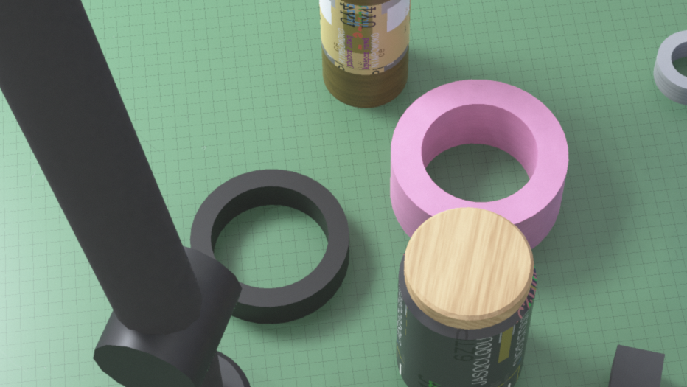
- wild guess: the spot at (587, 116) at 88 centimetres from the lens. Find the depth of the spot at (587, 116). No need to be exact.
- 118 centimetres.
